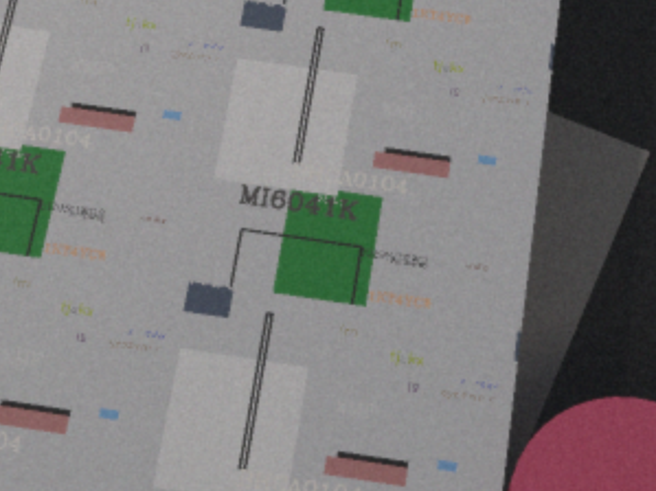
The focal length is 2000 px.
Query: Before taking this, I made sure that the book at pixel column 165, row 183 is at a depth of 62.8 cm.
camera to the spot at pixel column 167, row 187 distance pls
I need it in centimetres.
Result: 62.7
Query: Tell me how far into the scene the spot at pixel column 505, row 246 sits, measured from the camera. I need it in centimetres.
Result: 62.1
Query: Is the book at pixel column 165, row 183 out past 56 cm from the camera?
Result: Yes
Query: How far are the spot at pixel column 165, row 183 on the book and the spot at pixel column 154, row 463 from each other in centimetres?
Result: 9.1
